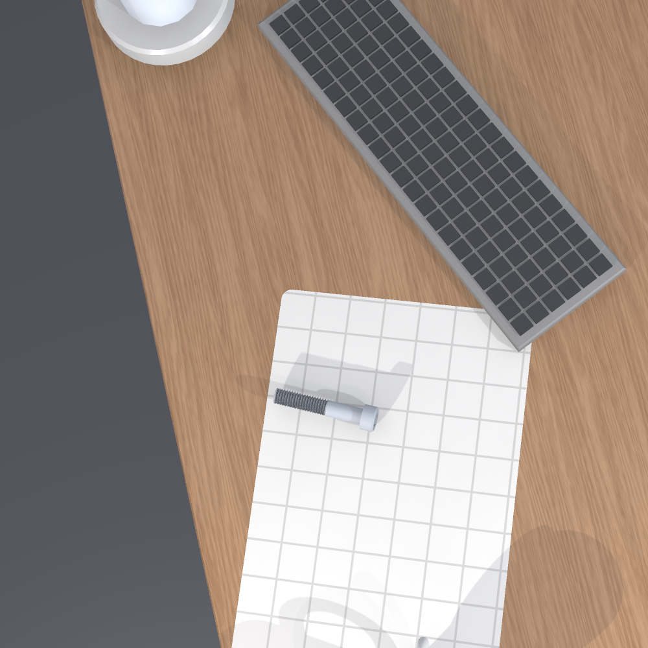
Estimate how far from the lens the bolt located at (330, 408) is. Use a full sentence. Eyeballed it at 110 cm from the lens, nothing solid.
Seen from the camera, the bolt located at (330, 408) lies at a depth of 136 cm.

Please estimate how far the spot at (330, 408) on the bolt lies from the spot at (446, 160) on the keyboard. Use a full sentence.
The 3D distance between the spot at (330, 408) on the bolt and the spot at (446, 160) on the keyboard comes to 27 cm.

